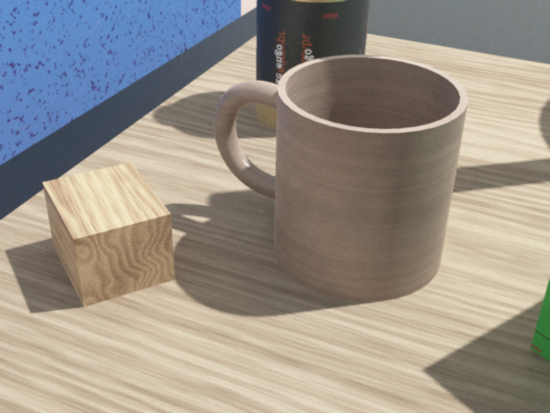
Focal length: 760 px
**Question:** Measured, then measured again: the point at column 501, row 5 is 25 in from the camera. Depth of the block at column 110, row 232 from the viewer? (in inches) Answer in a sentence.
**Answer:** It's 11 in away.

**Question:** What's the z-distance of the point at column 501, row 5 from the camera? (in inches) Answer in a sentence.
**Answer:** I'll go with the given 25 in.

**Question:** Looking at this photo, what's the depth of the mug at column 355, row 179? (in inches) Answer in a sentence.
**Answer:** It's 11 in away.

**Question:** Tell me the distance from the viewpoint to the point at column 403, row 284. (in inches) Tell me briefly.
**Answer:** Depth: 12 in.

